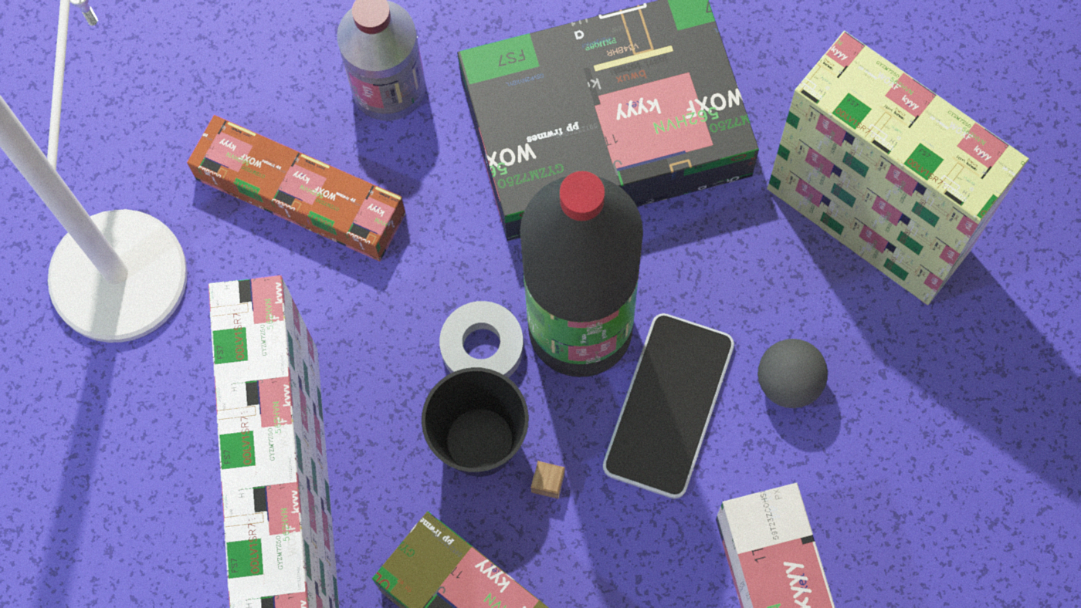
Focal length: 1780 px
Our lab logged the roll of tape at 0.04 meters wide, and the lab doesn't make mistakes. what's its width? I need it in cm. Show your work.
Physical size ~ 4.0 cm (your figure)
There's nothing to calculate: the width is 4.0 cm.
